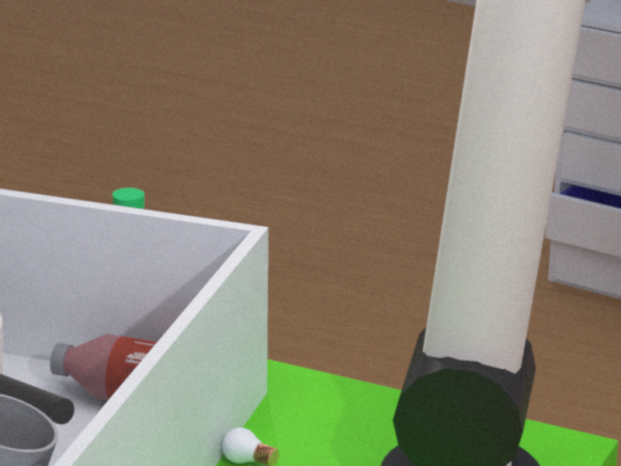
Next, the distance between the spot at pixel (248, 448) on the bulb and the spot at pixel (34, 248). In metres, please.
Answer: About 0.3 metres, straight-line.
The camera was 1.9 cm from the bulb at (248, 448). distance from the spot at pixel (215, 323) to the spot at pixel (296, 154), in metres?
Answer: That's roughly 2.5 metres.
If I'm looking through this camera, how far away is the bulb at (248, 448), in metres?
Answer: About 1.9 metres, going by the photo. Is 1.9 cm a typo?
